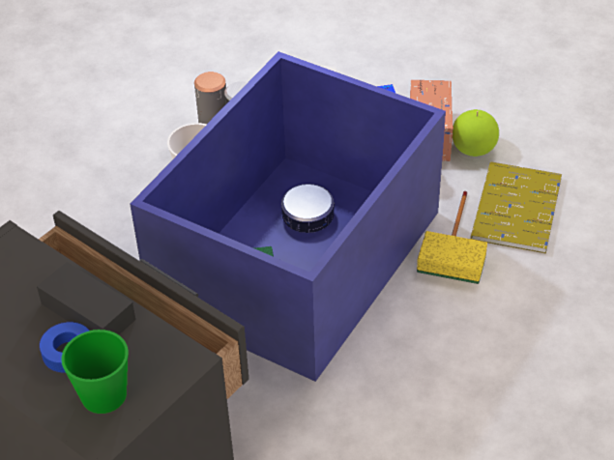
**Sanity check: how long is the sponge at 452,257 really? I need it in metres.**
0.1 meters

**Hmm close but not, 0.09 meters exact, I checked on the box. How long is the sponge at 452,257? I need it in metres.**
0.09 meters

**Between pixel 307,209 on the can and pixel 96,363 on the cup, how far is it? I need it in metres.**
0.56 meters

